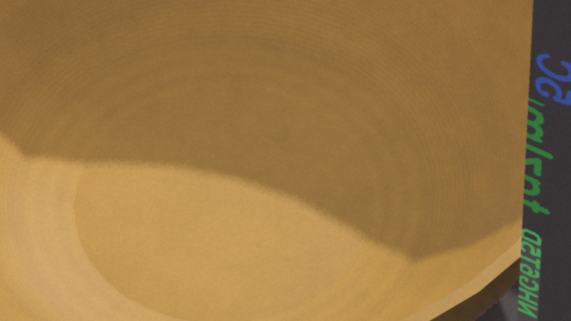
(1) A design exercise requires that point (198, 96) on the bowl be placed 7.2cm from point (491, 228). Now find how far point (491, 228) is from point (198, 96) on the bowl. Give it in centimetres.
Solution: 8.1 cm
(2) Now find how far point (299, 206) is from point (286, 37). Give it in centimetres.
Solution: 4.6 cm
